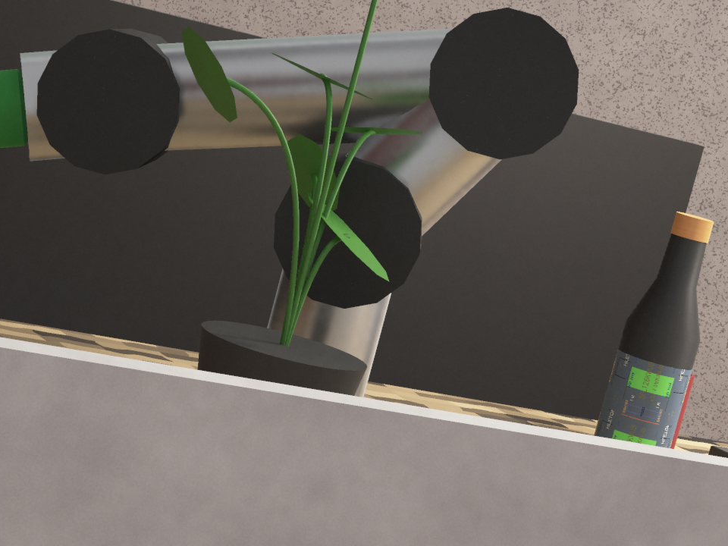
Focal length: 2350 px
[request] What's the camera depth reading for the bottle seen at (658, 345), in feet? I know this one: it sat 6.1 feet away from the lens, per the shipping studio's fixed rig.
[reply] 6.1
